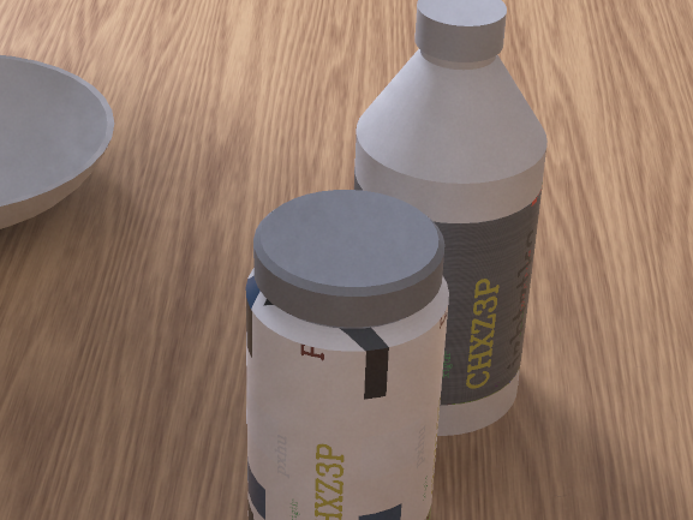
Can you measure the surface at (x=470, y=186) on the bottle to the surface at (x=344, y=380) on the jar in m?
0.093 metres
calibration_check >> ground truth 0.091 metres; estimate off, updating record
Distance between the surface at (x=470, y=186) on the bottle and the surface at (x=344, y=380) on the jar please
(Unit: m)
0.091 metres
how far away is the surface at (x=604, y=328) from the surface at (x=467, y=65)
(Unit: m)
0.164 metres
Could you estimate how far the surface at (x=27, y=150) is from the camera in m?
0.725 metres
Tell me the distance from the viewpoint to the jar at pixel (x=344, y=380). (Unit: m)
0.458 metres
